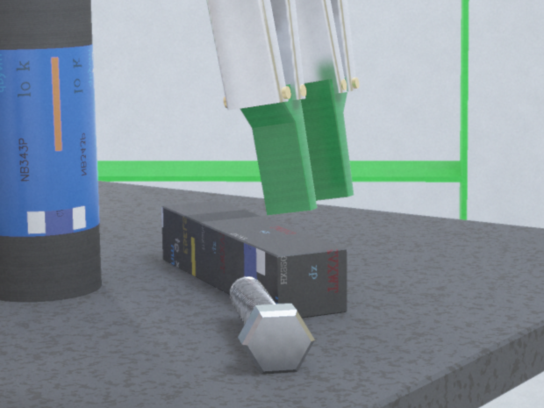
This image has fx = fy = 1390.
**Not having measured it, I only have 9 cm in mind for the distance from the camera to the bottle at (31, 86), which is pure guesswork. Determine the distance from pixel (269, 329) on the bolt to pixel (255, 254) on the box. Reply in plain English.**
I'd say 12.8 cm.

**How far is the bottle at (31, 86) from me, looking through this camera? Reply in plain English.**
Roughly 80.6 cm.

